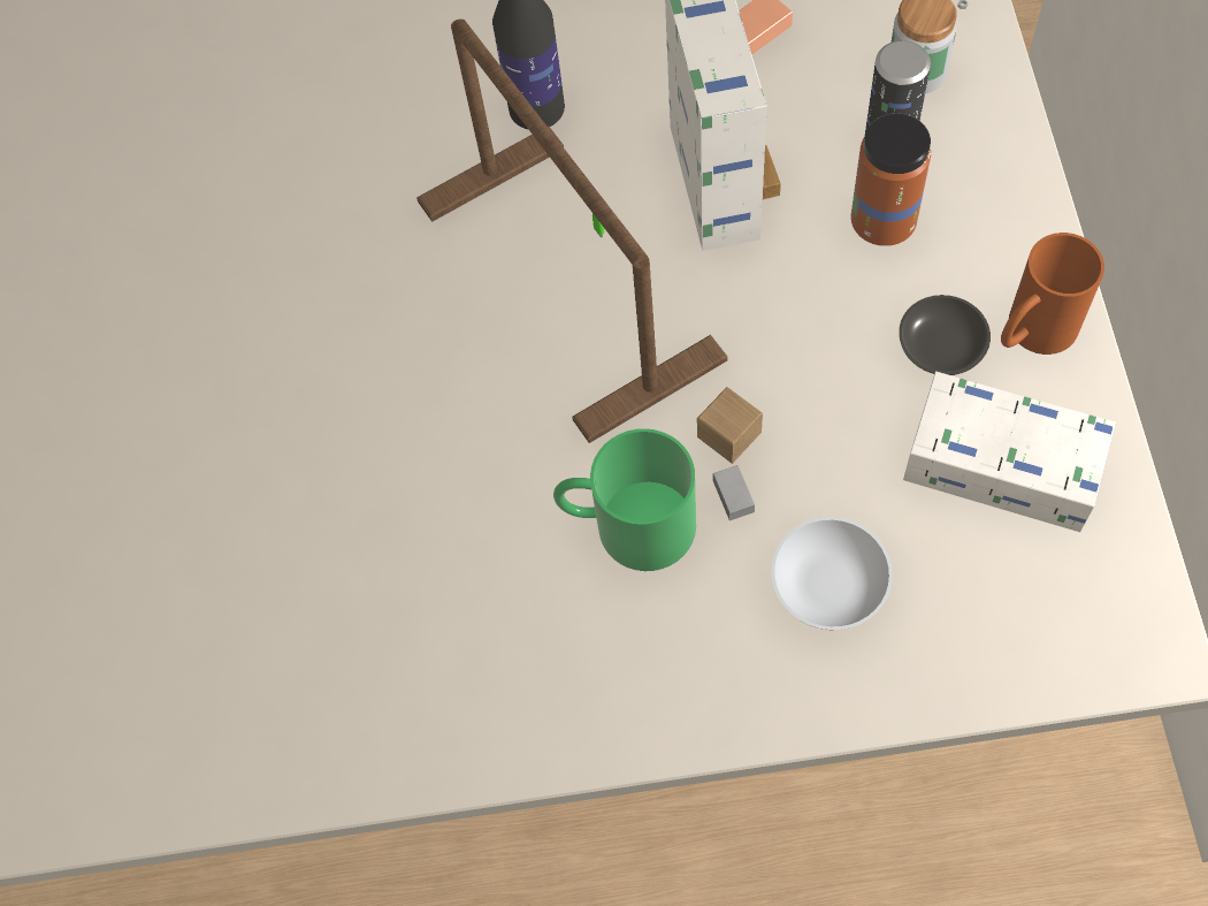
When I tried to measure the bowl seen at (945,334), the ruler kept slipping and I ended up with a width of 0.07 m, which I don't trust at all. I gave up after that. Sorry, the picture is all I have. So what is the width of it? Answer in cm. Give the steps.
Depth ≈ 153.5 cm
Endpoints: (899, 335), (989, 335)
Apparent size = 989 - 899 = 90 px
Focal length ≈ 1580 px
Physical size = depth * apparent size / focal length = 153.5 * 90 / 1580 = 8.7 cm
